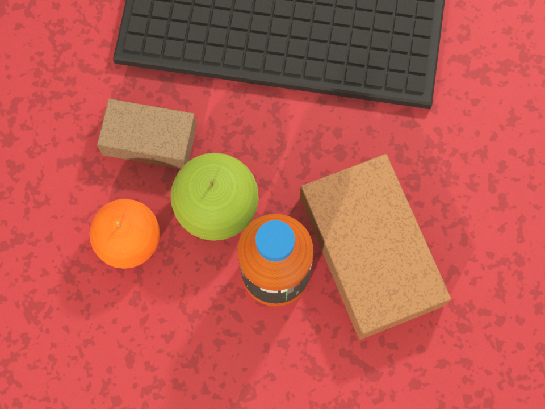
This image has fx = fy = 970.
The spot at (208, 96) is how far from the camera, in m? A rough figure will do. The camera sees the spot at (208, 96) at a depth of 0.92 meters.
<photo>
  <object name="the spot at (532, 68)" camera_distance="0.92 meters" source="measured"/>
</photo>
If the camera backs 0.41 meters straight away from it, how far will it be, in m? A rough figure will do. Going by the figure you gave, it's 1.33 meters.
